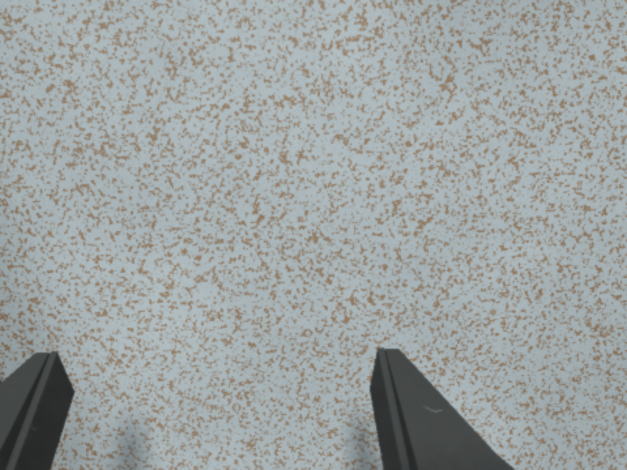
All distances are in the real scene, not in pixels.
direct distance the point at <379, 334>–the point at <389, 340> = 0.3 cm
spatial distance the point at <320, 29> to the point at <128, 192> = 6.4 cm
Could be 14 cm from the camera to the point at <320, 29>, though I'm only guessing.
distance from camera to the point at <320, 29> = 13.2 cm
